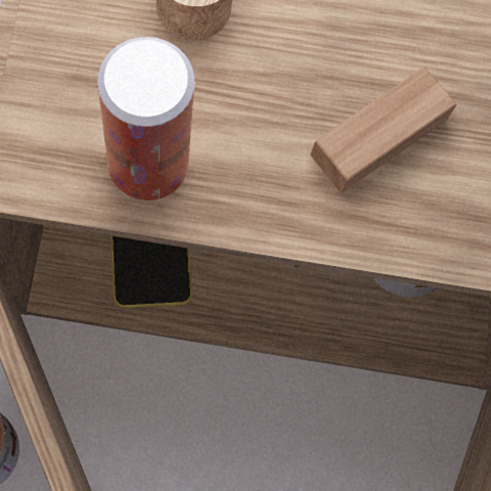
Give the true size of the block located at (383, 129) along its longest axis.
Approximately 9 centimetres.

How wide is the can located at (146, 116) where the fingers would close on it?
Approximately 5 centimetres.

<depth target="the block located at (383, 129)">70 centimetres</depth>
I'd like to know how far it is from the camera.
70 centimetres.

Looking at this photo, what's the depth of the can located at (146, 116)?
Approximately 59 centimetres.

